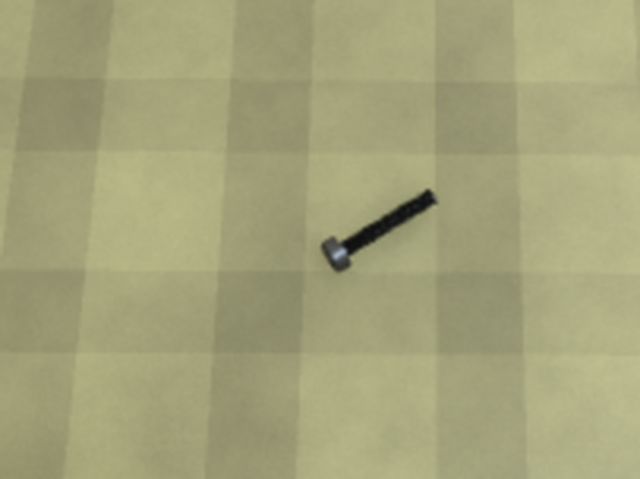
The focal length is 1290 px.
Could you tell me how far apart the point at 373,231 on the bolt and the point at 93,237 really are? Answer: 7.6 cm
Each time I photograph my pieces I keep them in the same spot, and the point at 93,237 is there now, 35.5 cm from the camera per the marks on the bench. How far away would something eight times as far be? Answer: 284 cm
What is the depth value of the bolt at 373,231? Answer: 34.4 cm
